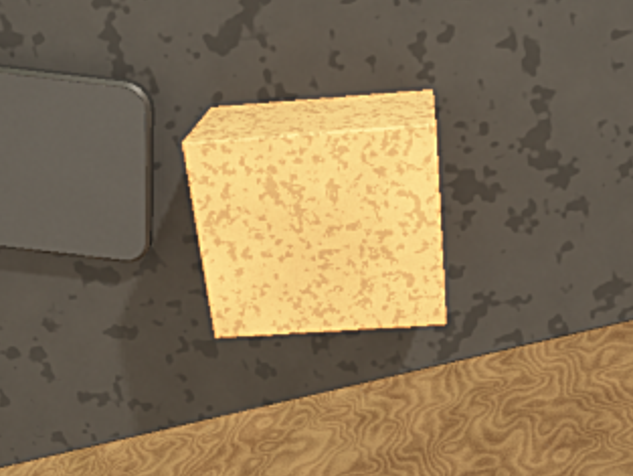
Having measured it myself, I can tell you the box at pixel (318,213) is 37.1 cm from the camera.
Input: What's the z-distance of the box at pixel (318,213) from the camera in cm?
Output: 37.1 cm
